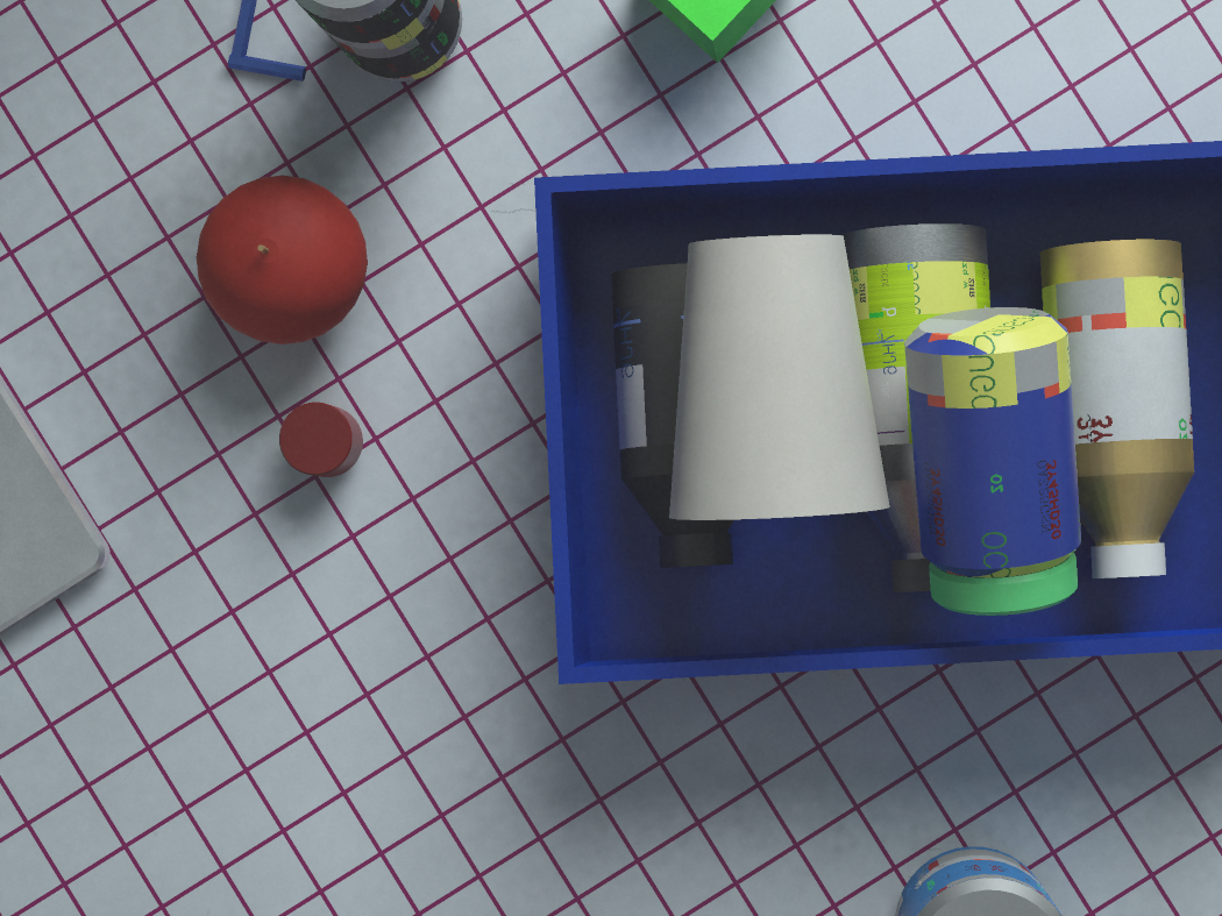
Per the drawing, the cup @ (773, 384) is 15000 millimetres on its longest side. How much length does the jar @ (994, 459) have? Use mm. 116 millimetres
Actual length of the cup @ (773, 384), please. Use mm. It looks closer to 105 millimetres, so I'd double-check that 15000 millimetres.
